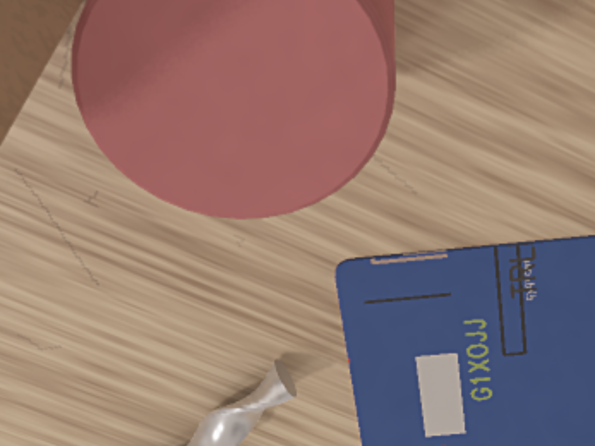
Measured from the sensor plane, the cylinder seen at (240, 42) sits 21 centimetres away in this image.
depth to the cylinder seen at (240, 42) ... 21 centimetres.
